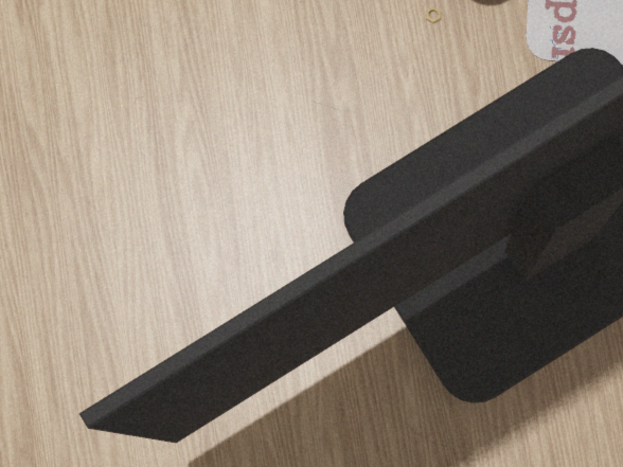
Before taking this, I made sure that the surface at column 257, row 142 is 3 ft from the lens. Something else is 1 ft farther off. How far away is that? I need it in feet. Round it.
4 ft
